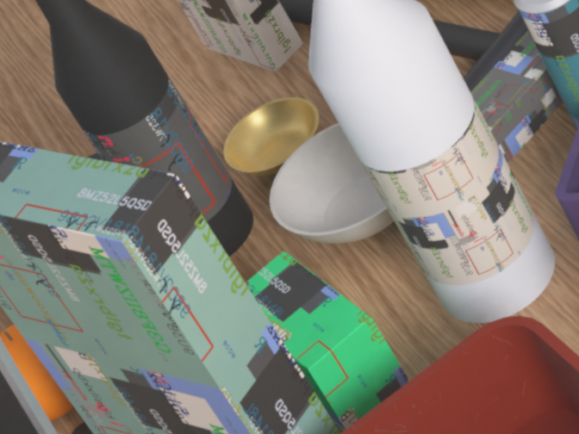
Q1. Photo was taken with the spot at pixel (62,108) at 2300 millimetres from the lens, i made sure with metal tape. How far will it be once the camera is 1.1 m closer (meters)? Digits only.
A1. 1.2

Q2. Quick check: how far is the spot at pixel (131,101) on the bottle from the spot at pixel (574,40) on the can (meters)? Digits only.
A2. 0.33

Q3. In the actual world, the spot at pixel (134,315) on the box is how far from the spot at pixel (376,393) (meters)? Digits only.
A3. 0.22

